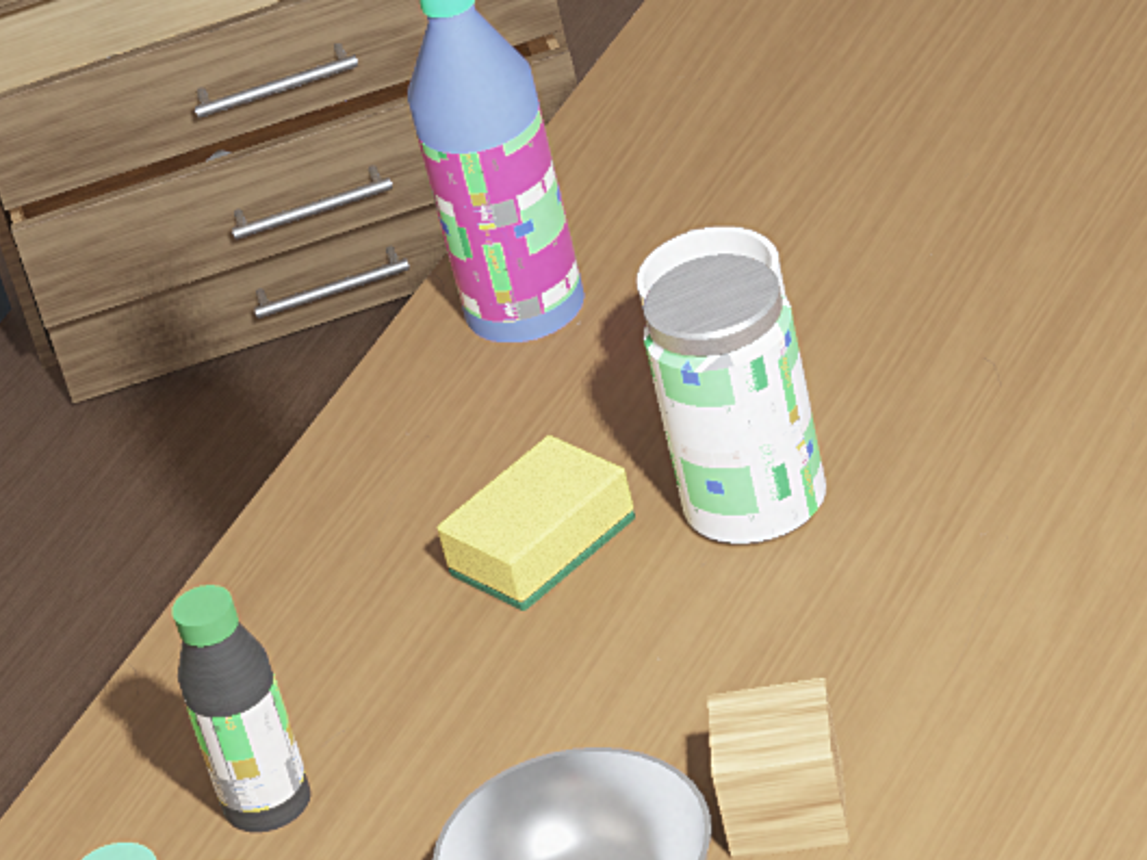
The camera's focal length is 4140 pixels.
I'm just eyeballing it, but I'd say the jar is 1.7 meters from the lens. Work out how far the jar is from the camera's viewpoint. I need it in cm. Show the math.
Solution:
Real size ≈ 7.3 cm
Endpoints: (663, 412), (805, 384)
Apparent size = √((805 − 663)² + (412 − 384)²) = 145 px
Depth = focal length × real size / apparent size = 4140 × 7.3 / 145 = 208.4 cm
